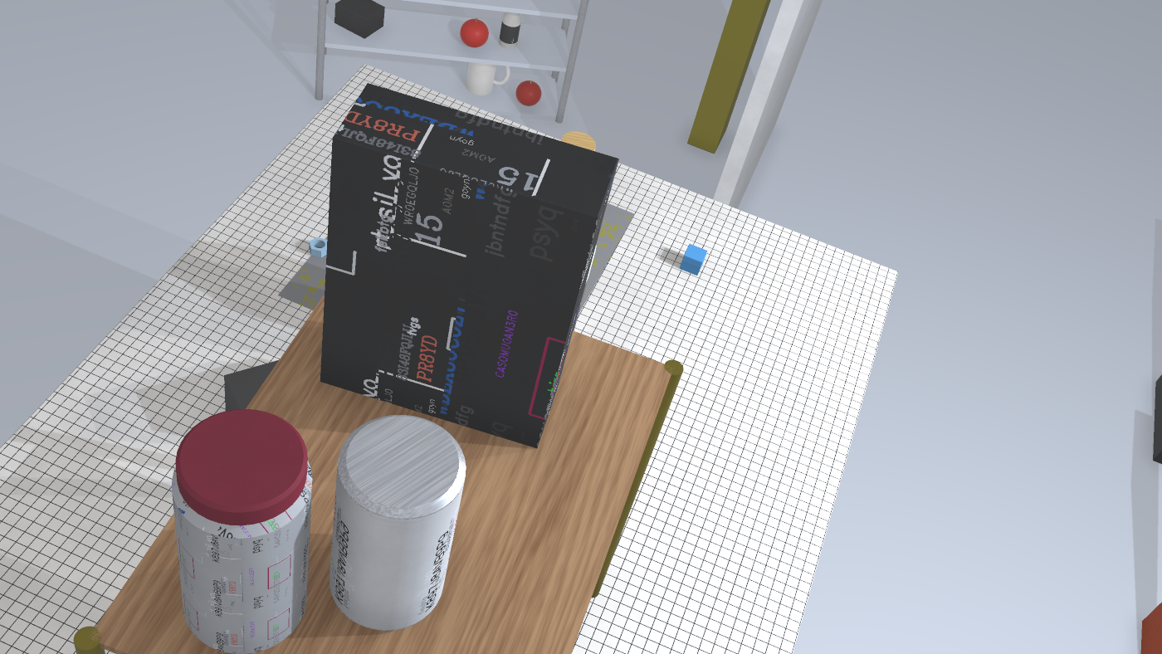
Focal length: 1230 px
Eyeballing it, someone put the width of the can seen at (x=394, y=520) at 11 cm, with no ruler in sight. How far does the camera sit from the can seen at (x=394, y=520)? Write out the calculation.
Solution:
Real size ~ 6.3 cm
Endpoints: (334, 518), (455, 527)
Size in pixels = sqrt((455 - 334)**2 + (527 - 518)**2) = 121 px
Distance = focal length * real size / size in pixels = 1230 * 6.3 / 121 = 64.0 cm
